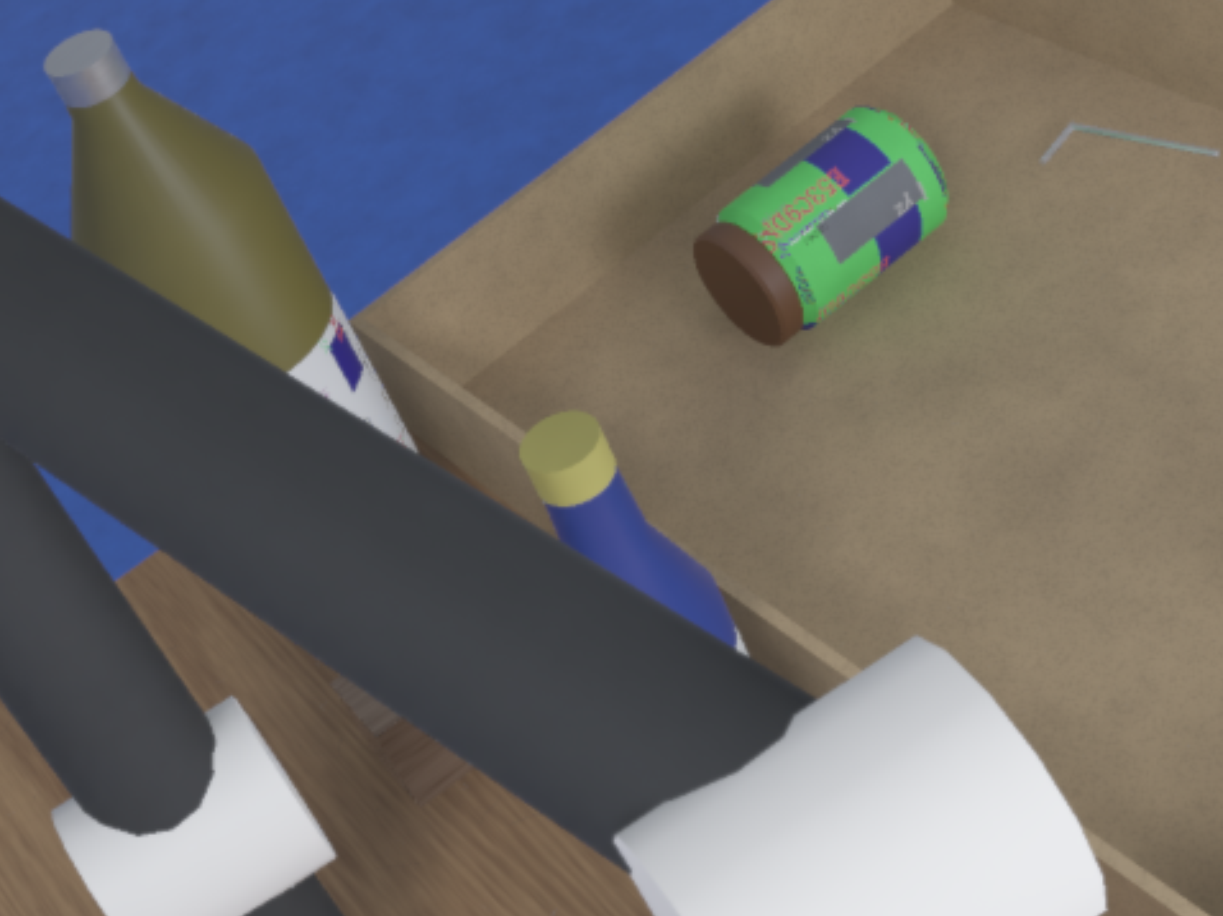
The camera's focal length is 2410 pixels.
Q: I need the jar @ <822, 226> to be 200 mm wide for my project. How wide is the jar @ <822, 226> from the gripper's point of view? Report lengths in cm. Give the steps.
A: Depth ~ 116.1 cm
Edge pixels: (775, 167), (868, 282)
Span in pixels = sqrt((868 - 775)**2 + (282 - 167)**2) = 148 px
Real span = depth * span in pixels / focal length = 116.1 * 148 / 2410 = 7.1 cm
